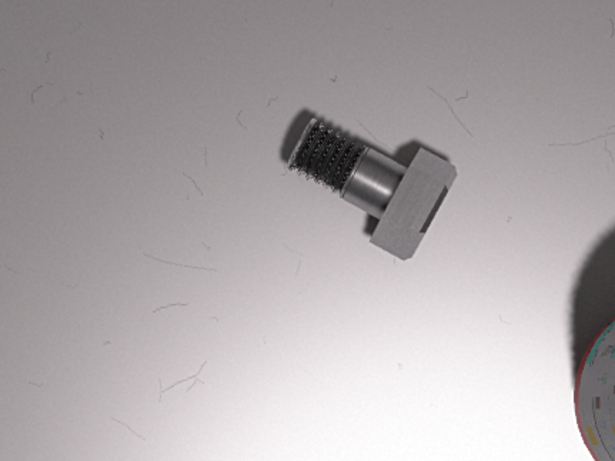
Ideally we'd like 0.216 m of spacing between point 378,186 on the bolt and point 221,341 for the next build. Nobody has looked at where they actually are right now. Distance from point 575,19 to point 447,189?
0.082 m
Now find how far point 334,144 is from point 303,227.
0.034 m
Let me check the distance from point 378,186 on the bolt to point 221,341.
0.077 m
